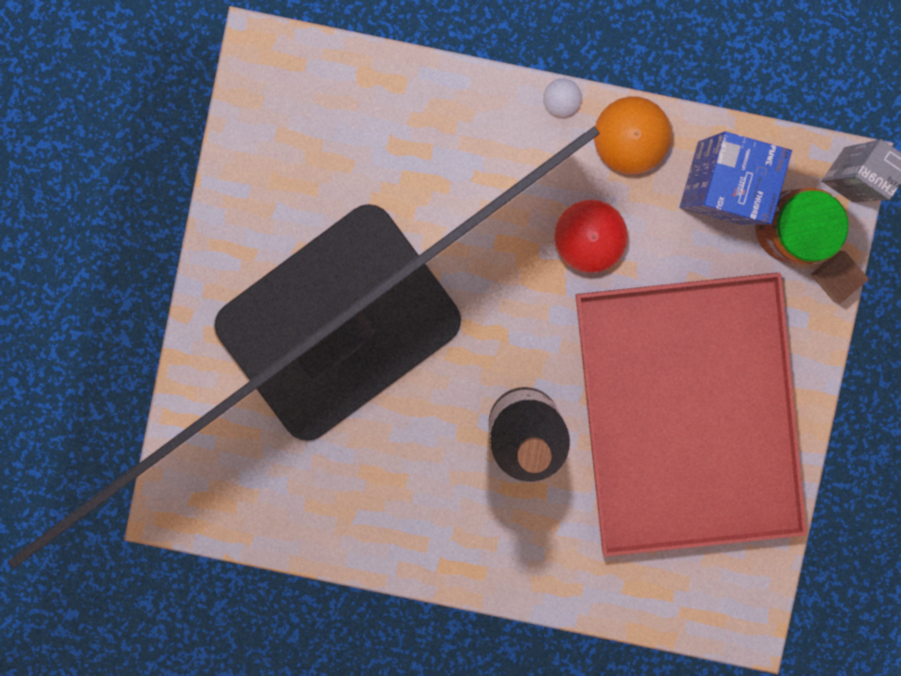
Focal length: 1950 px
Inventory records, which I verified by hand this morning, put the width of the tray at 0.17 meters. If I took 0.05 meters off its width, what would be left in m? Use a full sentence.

That comes to 0.12 meters.

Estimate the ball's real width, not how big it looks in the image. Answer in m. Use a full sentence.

For the ball, the width is 0.03 meters.

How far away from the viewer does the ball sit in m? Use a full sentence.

Relative to the camera, the ball sits at a depth of 1.59 meters.

